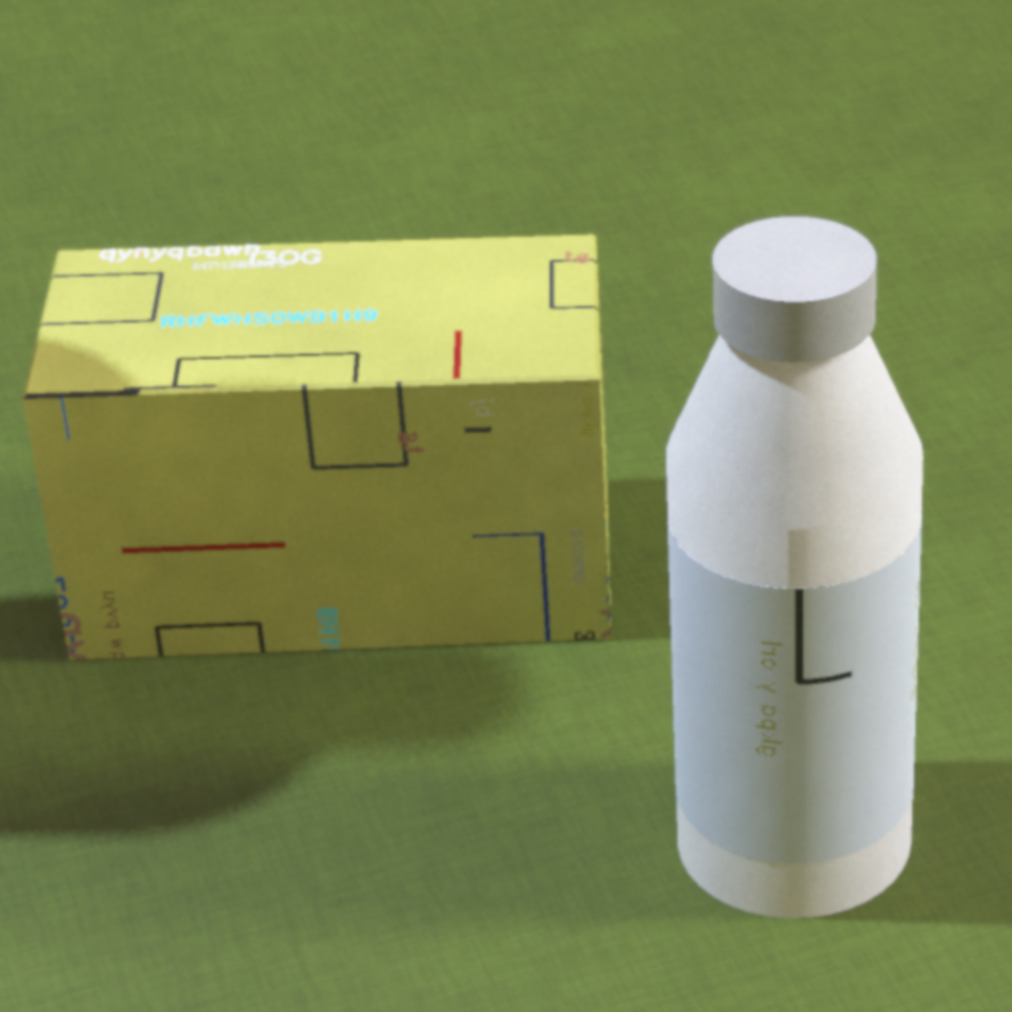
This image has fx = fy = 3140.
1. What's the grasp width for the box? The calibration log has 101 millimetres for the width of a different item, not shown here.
Around 122 millimetres, I'd say.
